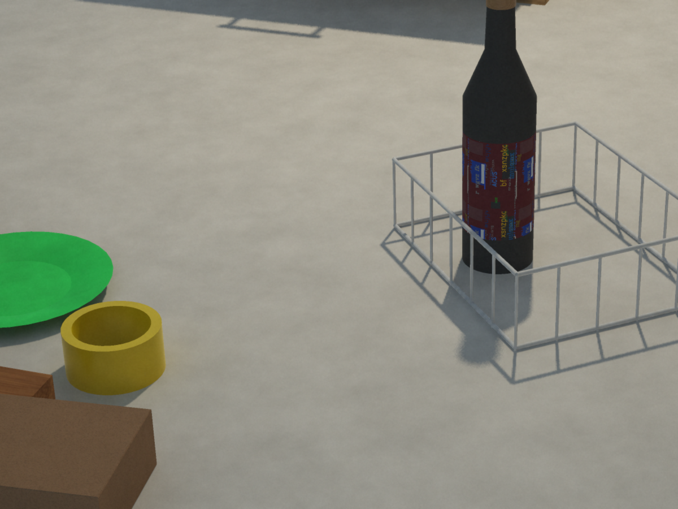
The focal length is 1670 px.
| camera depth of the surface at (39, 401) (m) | 1.46 |
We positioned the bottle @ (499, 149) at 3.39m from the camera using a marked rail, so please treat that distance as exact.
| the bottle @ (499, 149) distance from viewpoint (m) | 3.39 |
